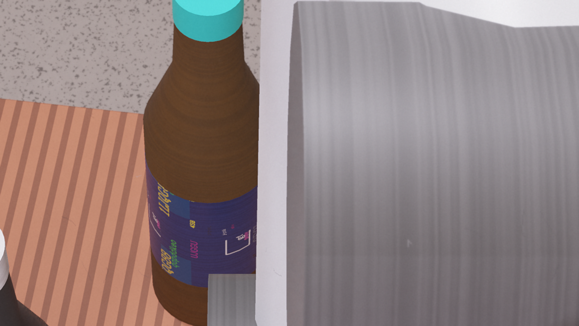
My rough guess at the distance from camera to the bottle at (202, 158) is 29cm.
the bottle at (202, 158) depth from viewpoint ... 80cm
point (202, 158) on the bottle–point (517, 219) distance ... 43cm
